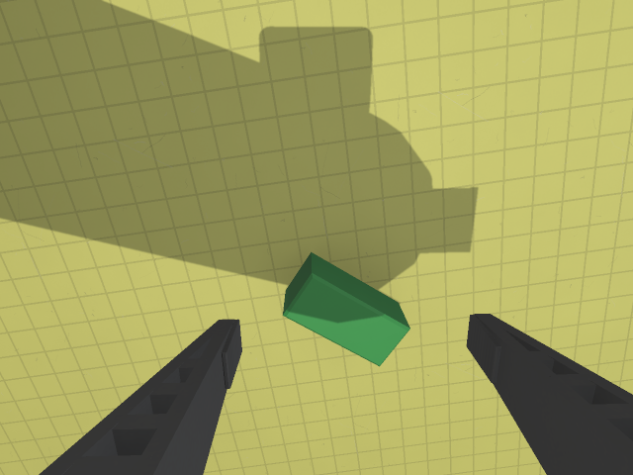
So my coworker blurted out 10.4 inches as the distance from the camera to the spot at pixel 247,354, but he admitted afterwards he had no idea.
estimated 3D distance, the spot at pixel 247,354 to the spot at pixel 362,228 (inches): 4
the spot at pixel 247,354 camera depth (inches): 8.6
